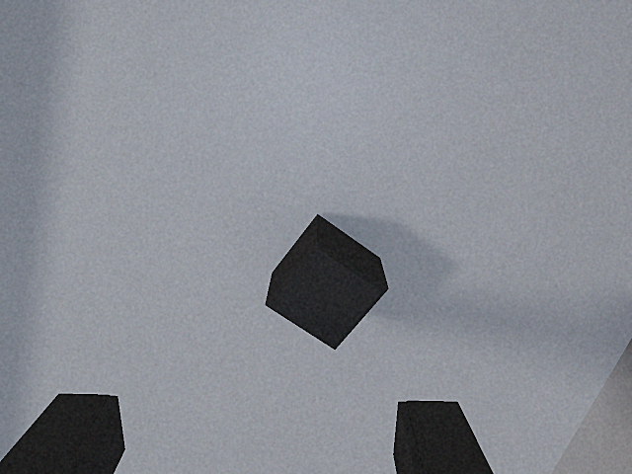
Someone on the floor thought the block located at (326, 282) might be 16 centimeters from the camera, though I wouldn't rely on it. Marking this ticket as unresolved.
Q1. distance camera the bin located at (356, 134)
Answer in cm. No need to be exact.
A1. About 14 centimeters.

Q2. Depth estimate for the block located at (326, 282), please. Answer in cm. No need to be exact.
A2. About 13 centimeters.

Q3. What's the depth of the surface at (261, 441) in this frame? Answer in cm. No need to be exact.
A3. About 18 centimeters.

